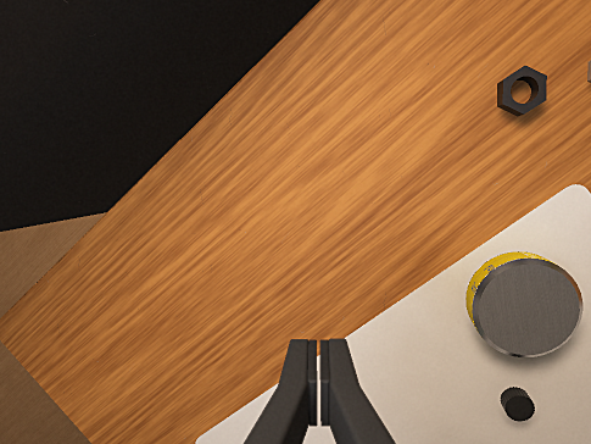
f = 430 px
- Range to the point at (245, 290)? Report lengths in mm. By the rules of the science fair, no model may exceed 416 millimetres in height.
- Approximately 424 millimetres
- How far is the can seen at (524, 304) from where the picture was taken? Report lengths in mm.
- Approximately 344 millimetres
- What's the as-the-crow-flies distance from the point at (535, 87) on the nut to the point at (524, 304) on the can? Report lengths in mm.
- Approximately 173 millimetres
